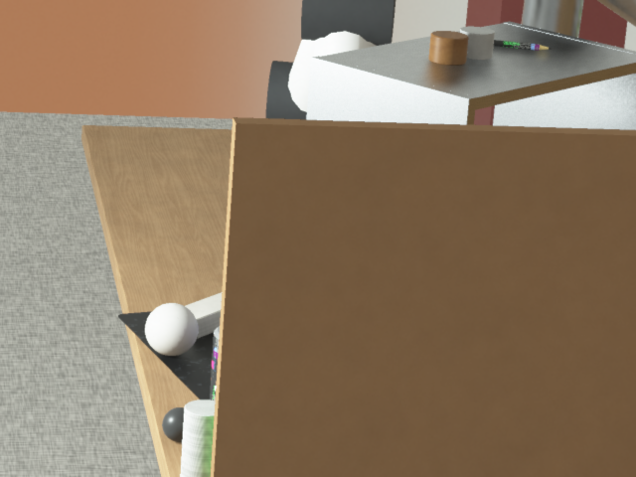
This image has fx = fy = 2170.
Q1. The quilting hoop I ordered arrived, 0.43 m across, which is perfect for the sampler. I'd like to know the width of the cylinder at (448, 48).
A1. About 0.04 m across.

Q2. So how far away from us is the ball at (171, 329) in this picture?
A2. The depth is 2.71 m.

